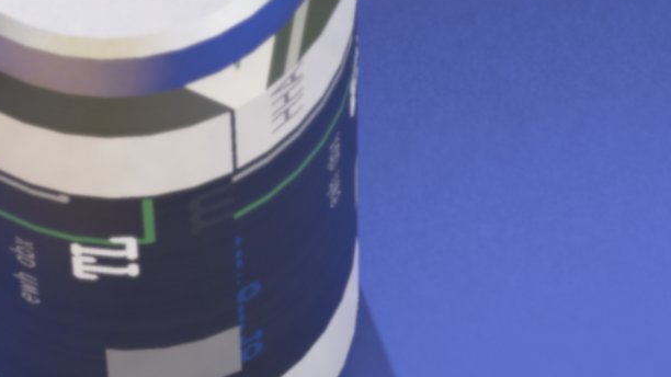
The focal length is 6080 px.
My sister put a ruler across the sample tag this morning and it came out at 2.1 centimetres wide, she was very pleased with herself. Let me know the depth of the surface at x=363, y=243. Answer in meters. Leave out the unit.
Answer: 0.94
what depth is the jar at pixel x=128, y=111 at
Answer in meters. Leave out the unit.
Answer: 0.809
